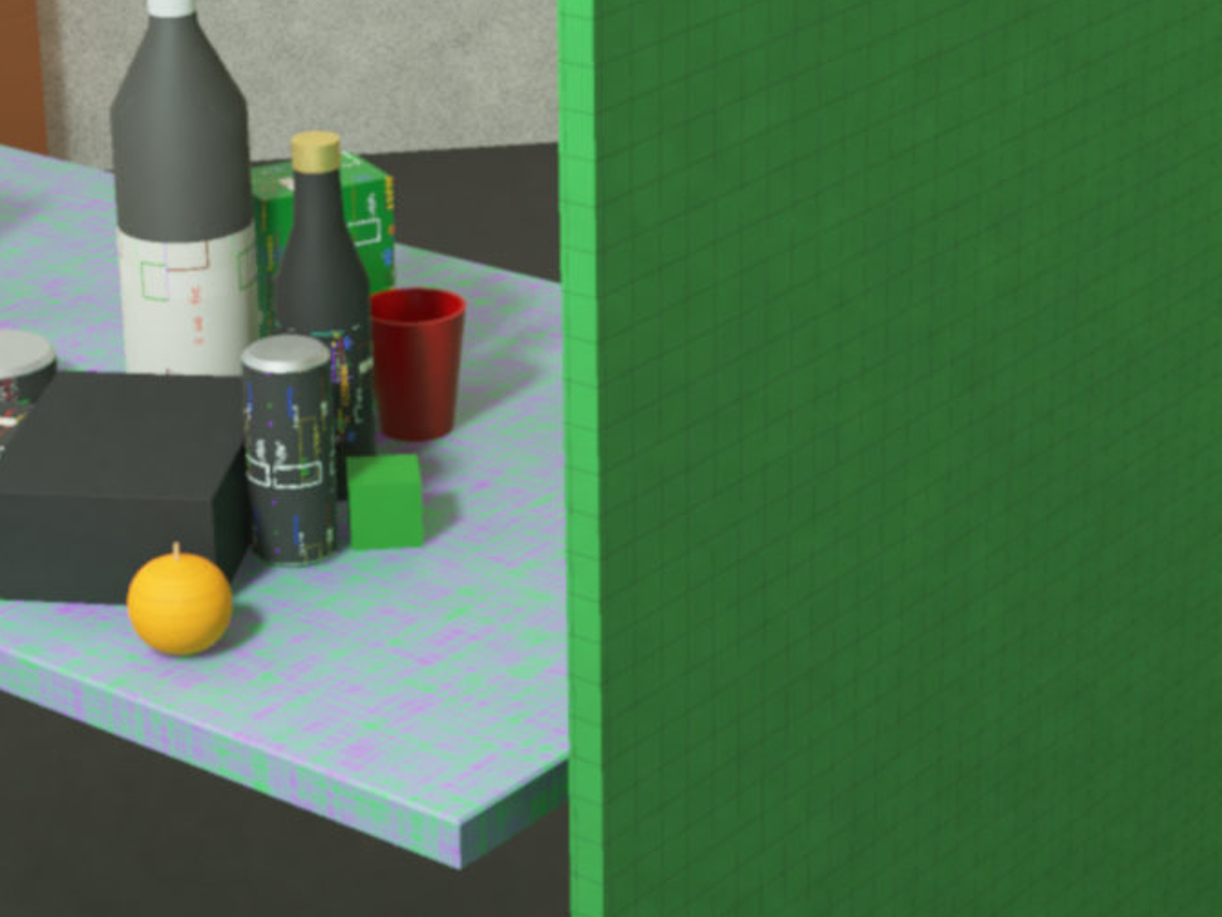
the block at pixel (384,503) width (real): 0.04 metres.
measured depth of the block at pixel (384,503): 2.06 metres.
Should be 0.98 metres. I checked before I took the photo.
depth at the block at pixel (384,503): 0.98 metres.
